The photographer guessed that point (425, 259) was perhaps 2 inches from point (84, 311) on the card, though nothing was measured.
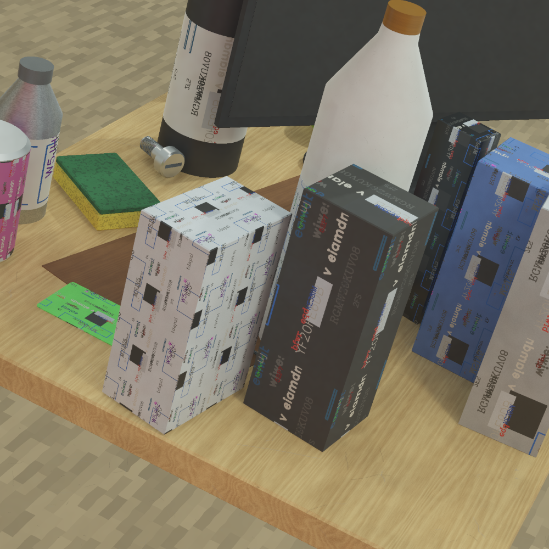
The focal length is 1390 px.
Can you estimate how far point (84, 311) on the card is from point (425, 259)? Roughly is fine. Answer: 12 inches
